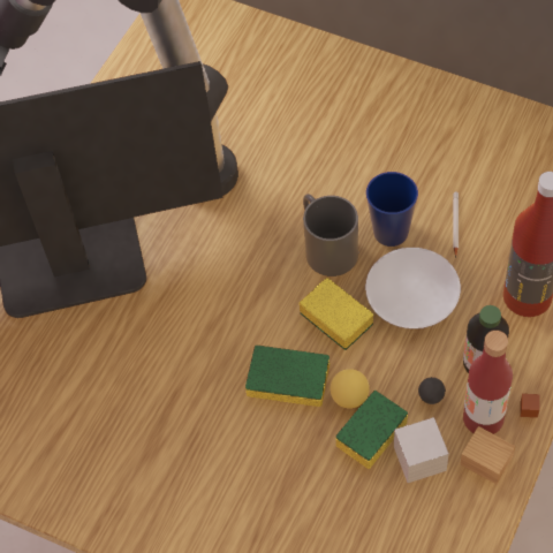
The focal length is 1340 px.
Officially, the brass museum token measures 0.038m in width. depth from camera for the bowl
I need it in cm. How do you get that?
True span ≈ 14.0 cm
Endpoints: (366, 288), (459, 288)
Apparent span = 459 - 366 = 93 px
Depth = focal length × true span / apparent span = 1340 × 14.0 / 93 = 201.7 cm
